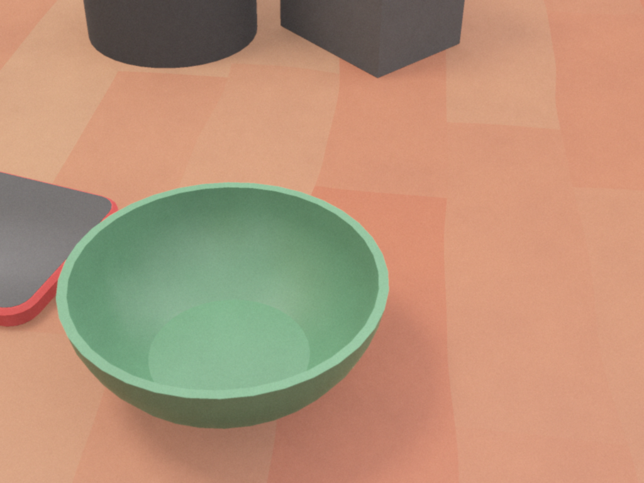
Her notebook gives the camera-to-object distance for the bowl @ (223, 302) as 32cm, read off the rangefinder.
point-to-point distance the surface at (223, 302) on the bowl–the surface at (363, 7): 18cm.
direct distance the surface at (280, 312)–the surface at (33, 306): 8cm.
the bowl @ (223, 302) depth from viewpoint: 32cm.
